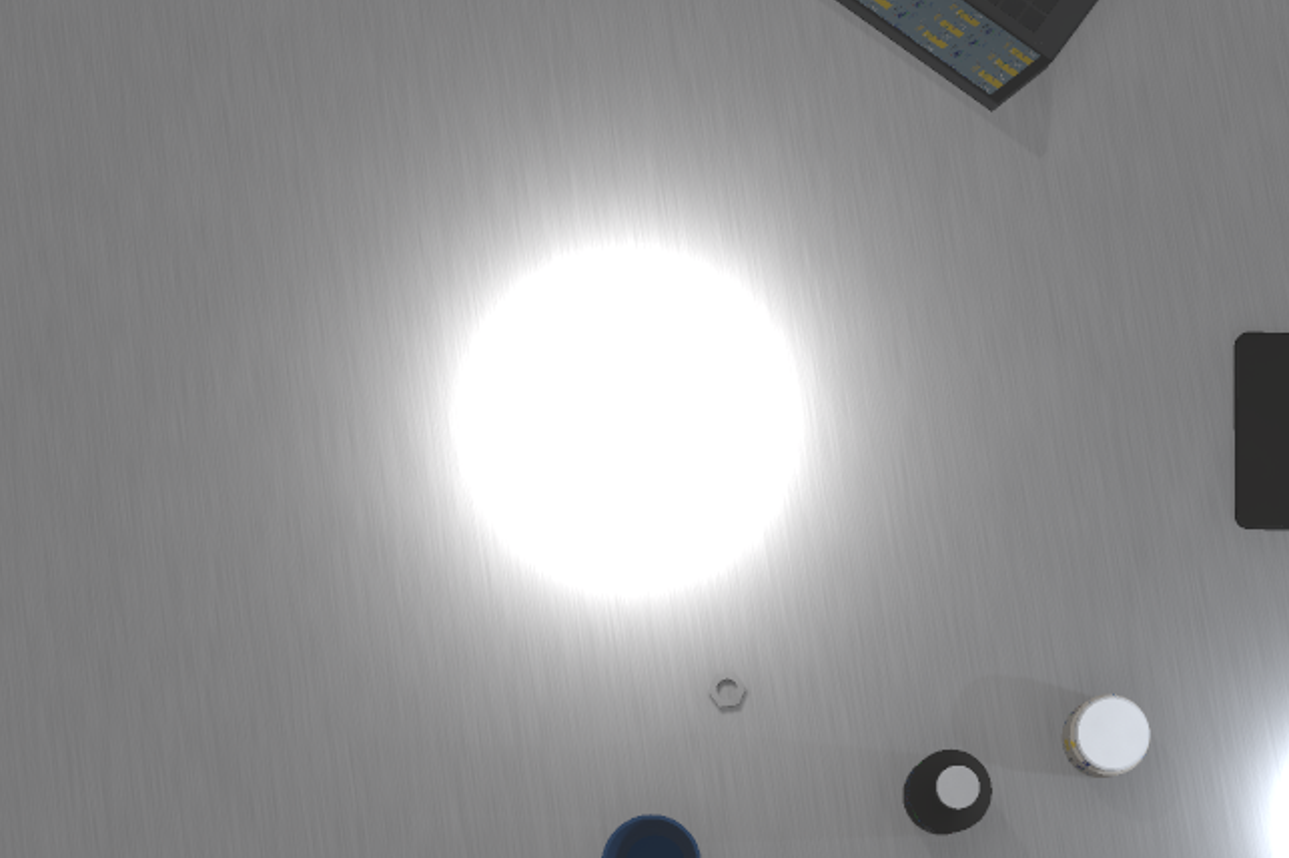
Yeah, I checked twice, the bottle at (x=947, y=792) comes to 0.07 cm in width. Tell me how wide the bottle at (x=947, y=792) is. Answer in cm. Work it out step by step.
0.07 cm can't be right, so I'll go by the picture.
Depth ≈ 236.4 cm
Endpoints: (916, 824), (979, 762)
Apparent size = √((979 − 916)² + (824 − 762)²) = 88 px
Focal length ≈ 3250 px
True size = depth × apparent size ÷ focal length = 236.4 × 88 ÷ 3250 = 6.4 cm
